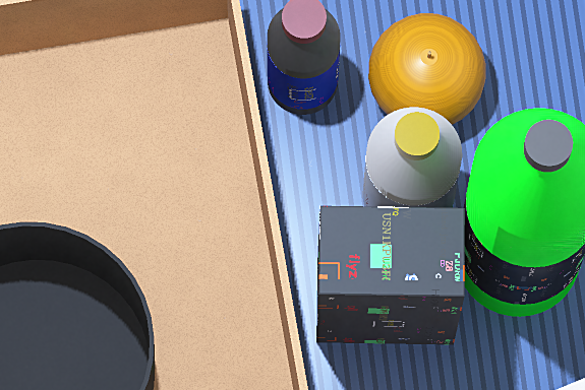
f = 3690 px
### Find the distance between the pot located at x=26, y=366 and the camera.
8.4 feet

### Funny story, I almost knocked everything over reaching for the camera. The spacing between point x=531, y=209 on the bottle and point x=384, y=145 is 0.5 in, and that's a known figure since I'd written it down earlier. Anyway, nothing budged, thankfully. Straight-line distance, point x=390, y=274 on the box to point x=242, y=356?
0.6 feet

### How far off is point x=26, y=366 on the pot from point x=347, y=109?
1 foot

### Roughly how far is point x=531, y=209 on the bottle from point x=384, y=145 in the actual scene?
About 0.5 feet, going by the photo. Is 0.5 in a typo?

